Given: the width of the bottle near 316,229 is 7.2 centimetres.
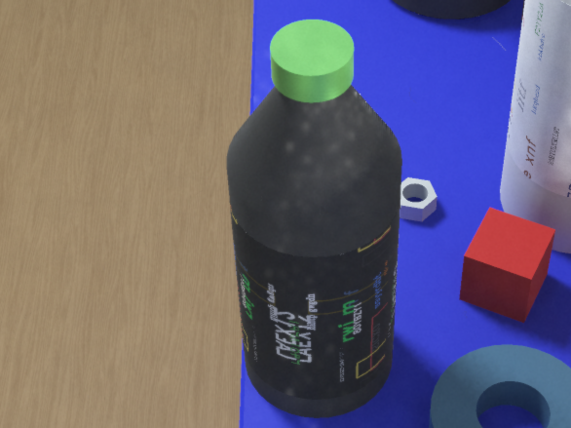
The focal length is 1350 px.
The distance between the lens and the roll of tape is 65.2 centimetres.
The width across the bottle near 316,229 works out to 7.2 centimetres.
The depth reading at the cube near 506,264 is 67.6 centimetres.
